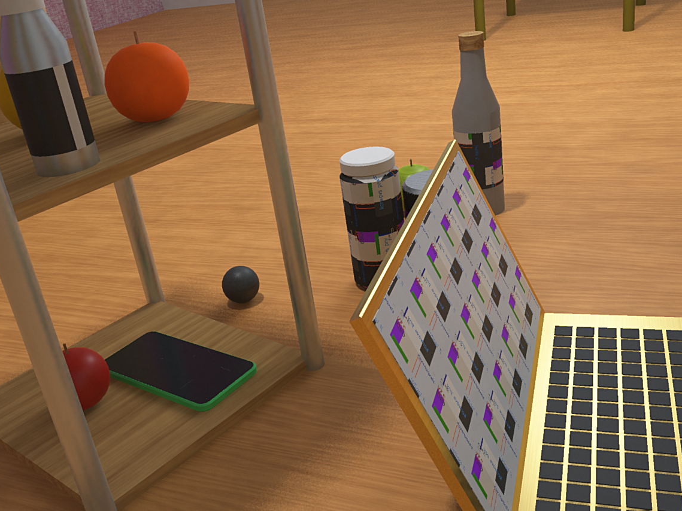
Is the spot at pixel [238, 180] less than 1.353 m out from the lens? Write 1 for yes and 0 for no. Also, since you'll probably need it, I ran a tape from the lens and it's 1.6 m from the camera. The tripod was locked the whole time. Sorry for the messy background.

0

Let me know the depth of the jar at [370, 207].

1.002 m

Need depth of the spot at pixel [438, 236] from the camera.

0.705 m

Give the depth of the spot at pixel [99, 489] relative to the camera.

0.689 m

